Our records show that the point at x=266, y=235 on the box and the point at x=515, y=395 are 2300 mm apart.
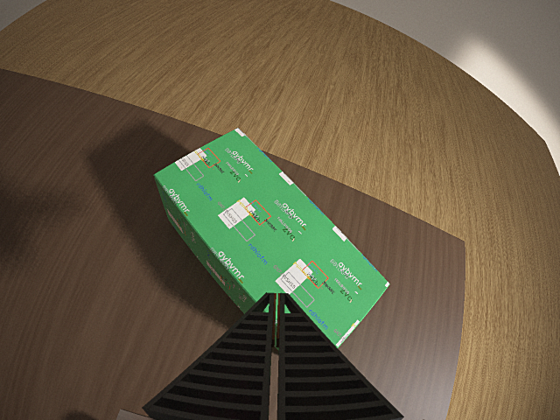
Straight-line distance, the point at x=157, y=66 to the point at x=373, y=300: 2046 mm.
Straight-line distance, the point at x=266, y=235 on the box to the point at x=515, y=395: 2300 mm.
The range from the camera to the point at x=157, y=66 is 1614 mm.
